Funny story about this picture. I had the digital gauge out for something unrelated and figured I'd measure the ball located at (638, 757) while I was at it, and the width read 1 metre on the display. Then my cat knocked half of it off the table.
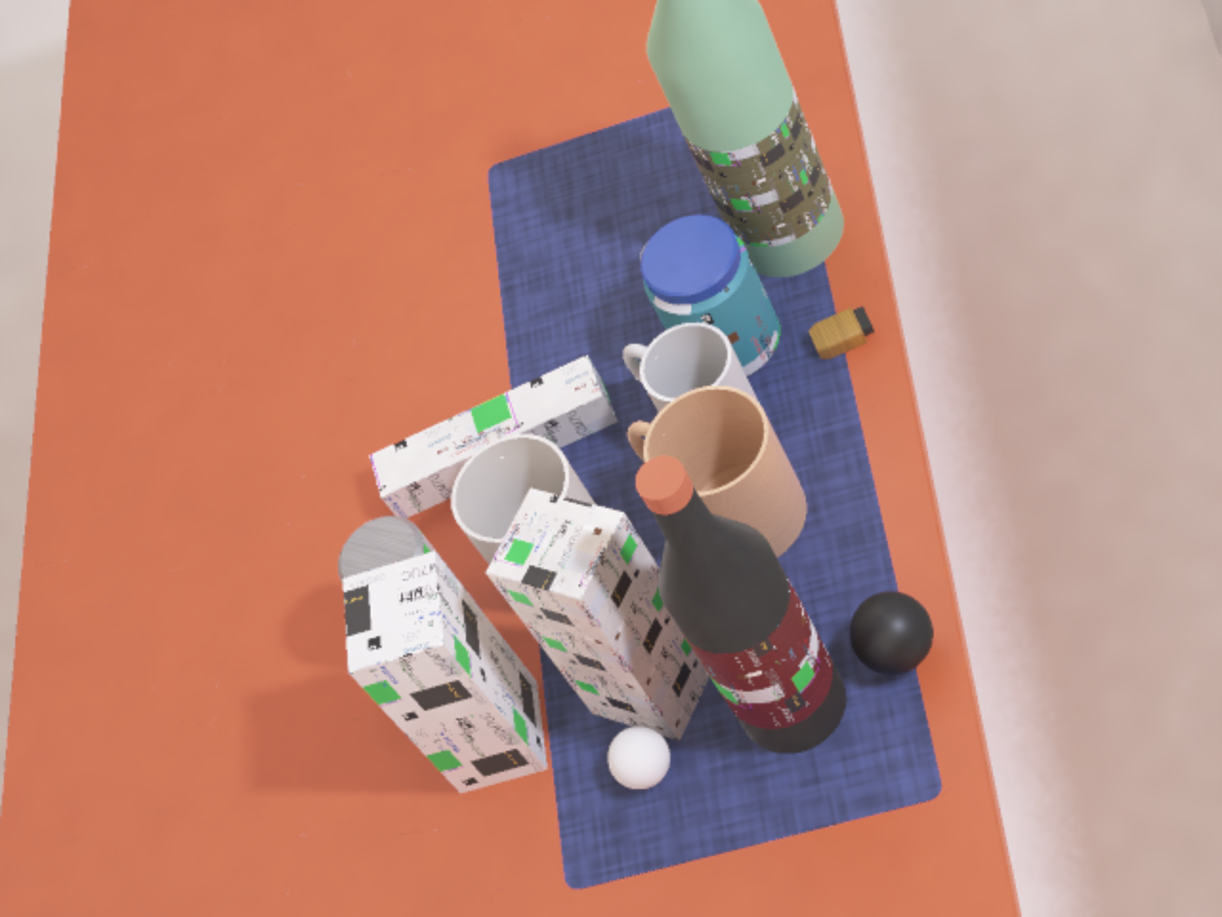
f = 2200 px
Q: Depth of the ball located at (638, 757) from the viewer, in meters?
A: 1.49 metres.
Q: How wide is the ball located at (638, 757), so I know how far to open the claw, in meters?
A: I think there's been a mix-up: it looks like 0.04 metres, not 1 metre.
